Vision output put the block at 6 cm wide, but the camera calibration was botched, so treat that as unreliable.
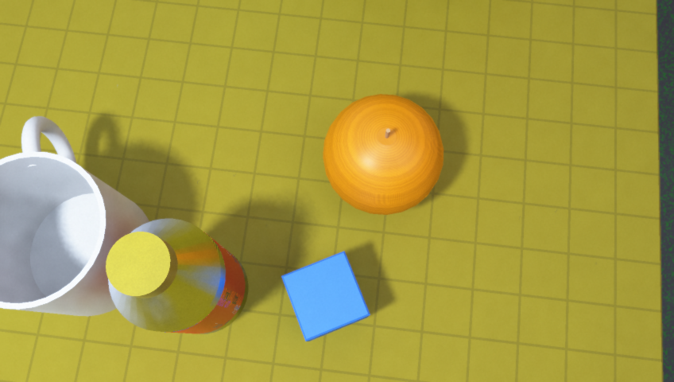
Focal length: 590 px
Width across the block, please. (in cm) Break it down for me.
Depth: about 36.7 cm
Opposite edges: (294, 309), (357, 283)
Size in the image = sqrt((357 - 294)^2 + (309 - 283)^2) = 68 px
Physical size = depth * size in the image / focal length = 36.7 * 68 / 590 = 4.2 cm
